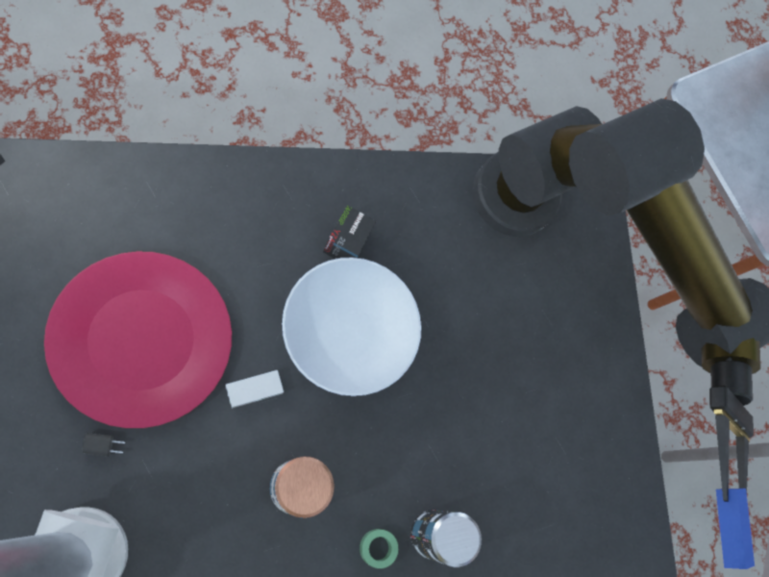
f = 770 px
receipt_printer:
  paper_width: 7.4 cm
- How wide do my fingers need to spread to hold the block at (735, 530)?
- about 4.2 cm
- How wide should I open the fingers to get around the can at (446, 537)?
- about 6.2 cm
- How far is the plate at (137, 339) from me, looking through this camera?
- about 107.1 cm
